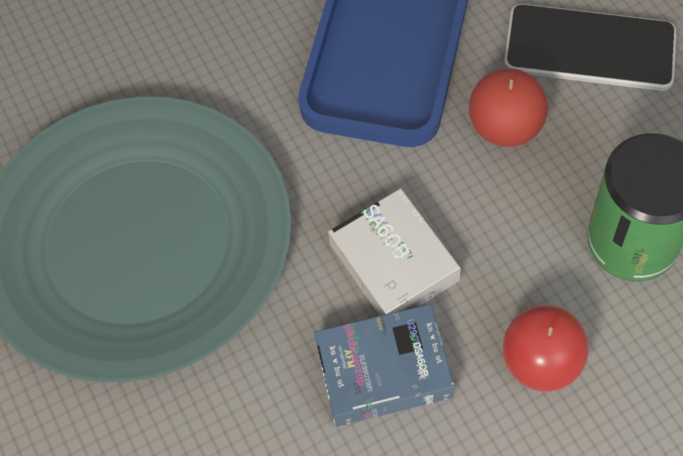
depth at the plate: 915 millimetres
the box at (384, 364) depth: 845 millimetres
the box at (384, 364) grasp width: 89 millimetres
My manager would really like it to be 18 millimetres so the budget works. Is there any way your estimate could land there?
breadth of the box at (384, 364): 89 millimetres
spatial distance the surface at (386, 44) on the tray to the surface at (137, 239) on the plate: 269 millimetres
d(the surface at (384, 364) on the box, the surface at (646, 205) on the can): 221 millimetres
